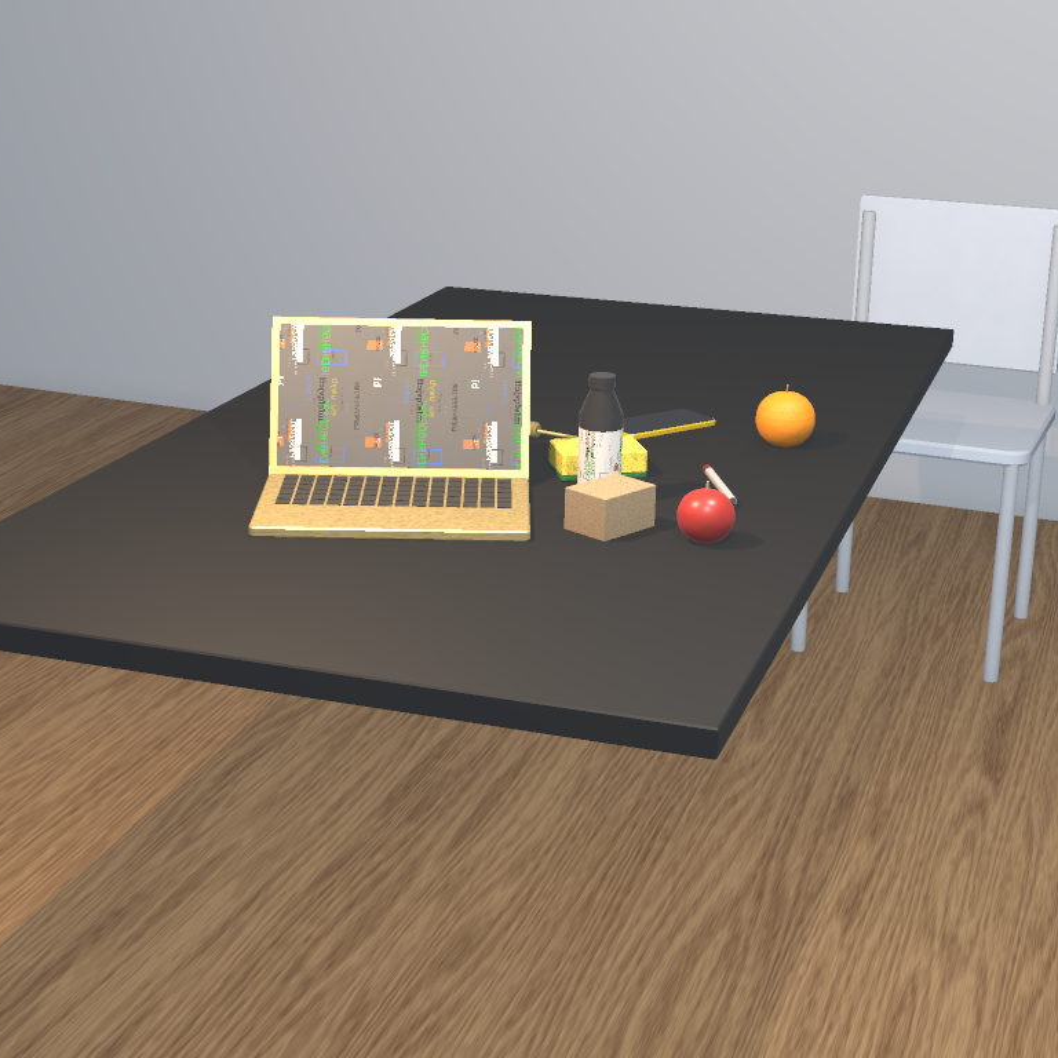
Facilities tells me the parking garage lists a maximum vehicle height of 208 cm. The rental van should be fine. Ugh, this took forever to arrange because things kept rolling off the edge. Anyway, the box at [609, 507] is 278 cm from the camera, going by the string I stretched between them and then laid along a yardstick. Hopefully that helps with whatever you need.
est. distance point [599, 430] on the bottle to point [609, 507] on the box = 17 cm.
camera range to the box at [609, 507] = 278 cm.
